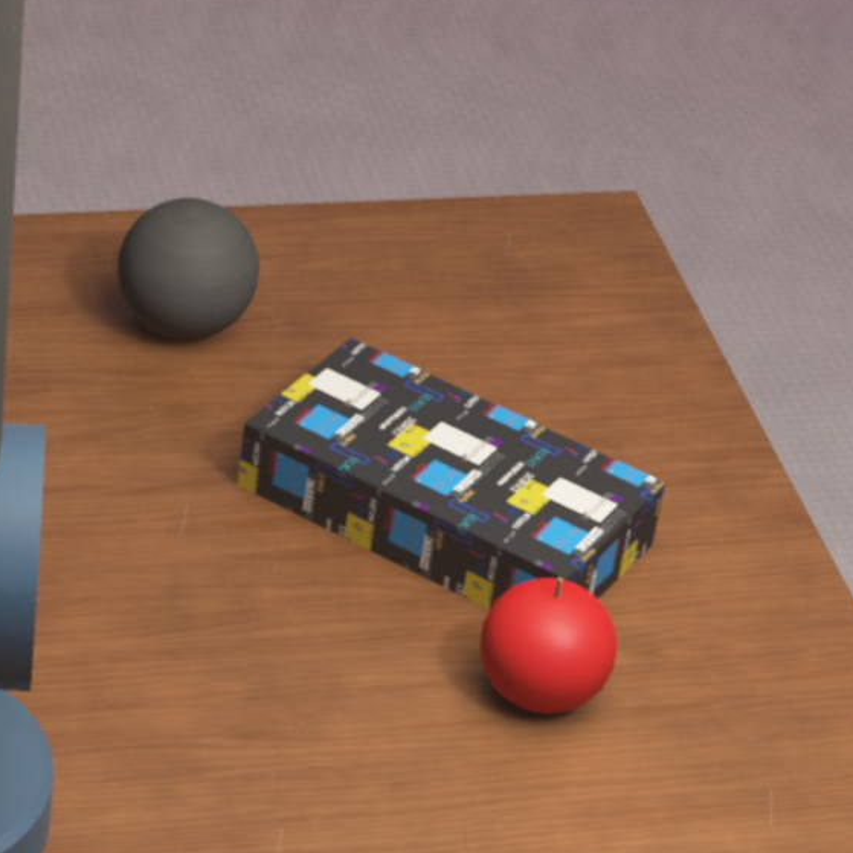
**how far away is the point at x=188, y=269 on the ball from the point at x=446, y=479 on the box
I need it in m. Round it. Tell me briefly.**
roughly 0.2 m

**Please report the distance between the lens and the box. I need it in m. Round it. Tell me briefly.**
The depth is 1.5 m.

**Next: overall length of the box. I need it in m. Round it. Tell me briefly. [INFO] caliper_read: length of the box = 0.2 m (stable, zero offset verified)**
0.2 m.

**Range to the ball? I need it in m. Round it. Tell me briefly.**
1.7 m from the camera.

